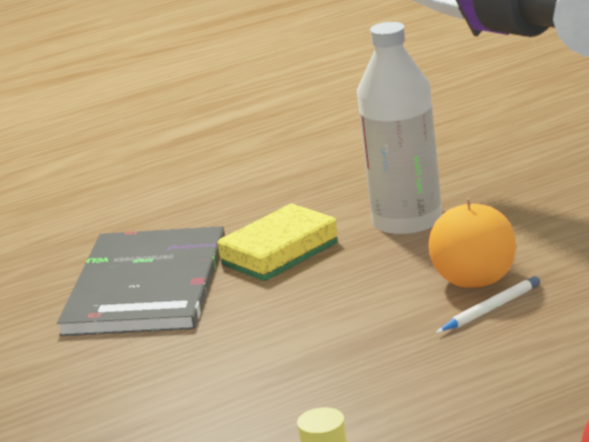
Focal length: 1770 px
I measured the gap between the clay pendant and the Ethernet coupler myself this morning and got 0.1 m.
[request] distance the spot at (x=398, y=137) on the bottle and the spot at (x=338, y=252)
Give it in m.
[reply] 0.12 m
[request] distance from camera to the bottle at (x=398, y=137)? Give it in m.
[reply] 1.58 m
